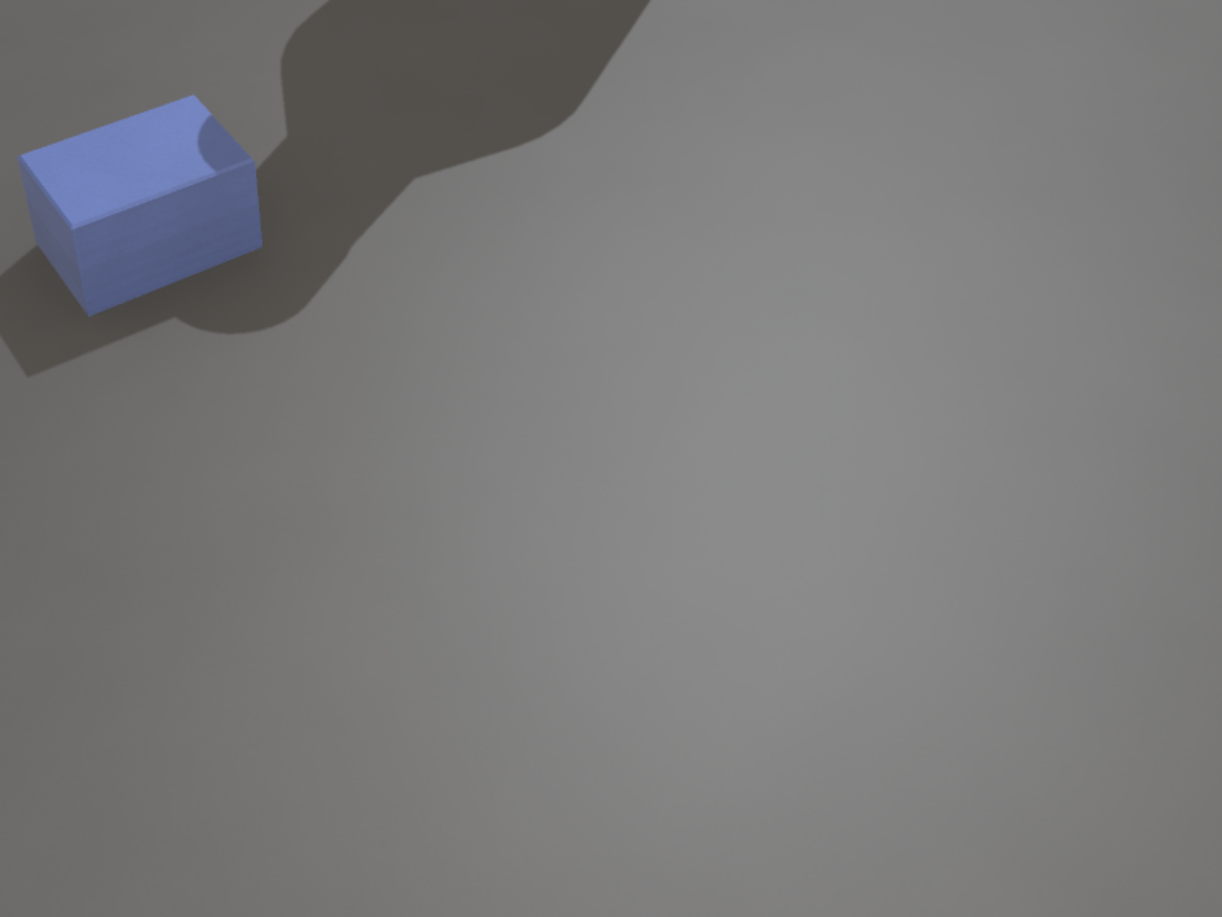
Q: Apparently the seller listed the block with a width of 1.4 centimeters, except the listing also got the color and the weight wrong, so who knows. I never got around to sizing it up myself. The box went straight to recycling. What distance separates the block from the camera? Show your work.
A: Physical size: about 5.7 cm
Edge pixels: (36, 242), (253, 165)
Apparent size = sqrt((253 - 36)^2 + (242 - 165)^2) = 230 px
Focal length: about 1540 px
Distance = focal length * physical size / apparent size = 1540 * 5.7 / 230 = 38.2 cm
